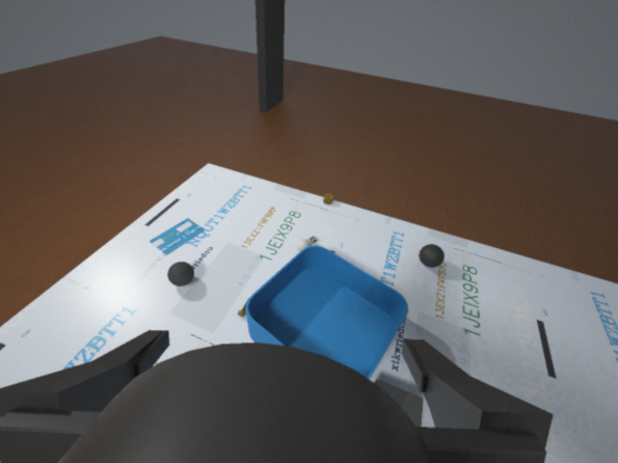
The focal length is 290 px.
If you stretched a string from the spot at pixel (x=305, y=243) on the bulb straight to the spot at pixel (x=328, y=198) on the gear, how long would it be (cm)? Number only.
15
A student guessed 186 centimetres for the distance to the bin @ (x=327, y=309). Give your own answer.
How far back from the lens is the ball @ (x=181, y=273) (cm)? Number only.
44
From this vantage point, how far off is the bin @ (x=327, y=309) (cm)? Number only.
46
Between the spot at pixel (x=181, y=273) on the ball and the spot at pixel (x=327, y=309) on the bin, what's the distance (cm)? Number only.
23
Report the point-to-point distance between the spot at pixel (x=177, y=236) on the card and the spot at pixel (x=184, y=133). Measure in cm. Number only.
238
